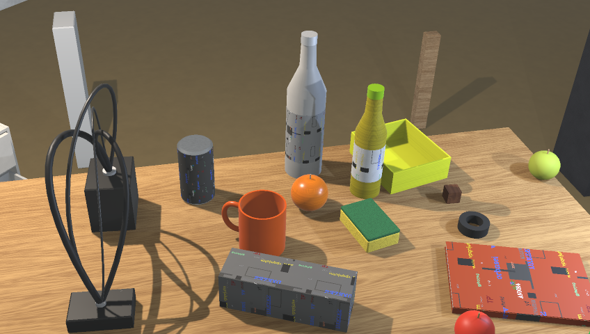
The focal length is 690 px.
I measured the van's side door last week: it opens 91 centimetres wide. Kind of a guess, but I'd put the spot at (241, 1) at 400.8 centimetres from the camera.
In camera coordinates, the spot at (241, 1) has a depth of 460.2 centimetres.
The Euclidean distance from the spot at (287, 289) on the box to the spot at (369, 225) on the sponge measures 24.9 centimetres.
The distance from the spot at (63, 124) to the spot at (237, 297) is 244.7 centimetres.
